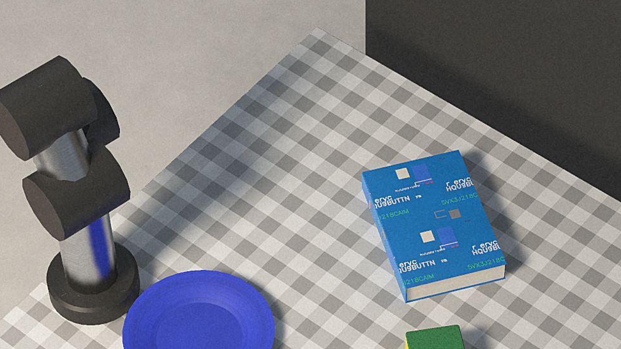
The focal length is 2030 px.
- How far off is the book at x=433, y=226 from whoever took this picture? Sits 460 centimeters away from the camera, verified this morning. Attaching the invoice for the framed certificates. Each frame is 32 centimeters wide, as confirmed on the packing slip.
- The camera sees the book at x=433, y=226 at a depth of 460 centimeters.
